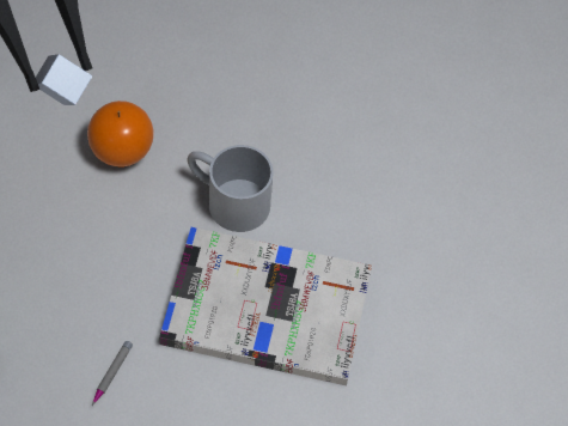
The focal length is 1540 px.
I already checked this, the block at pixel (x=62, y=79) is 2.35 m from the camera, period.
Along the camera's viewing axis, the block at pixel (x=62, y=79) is 2.35 m out.
